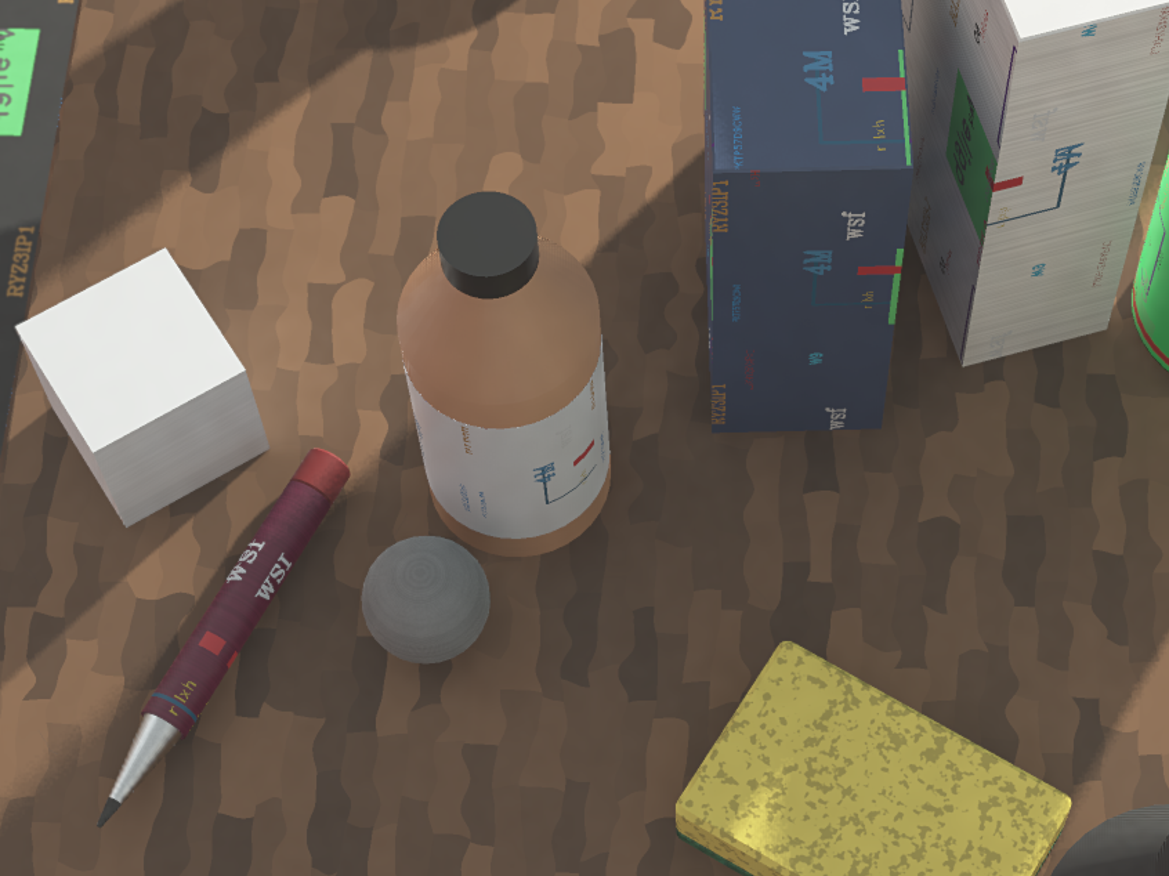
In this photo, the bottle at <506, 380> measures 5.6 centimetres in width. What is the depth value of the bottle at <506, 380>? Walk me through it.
Actual size = 5.6 cm (as stated)
Edges: (409, 387), (602, 360)
Apparent size = sqrt((602 - 409)**2 + (387 - 360)**2) = 195 px
Focal length ~ 2690 px
Depth = focal length * actual size / apparent size = 2690 * 5.6 / 195 = 77.3 cm
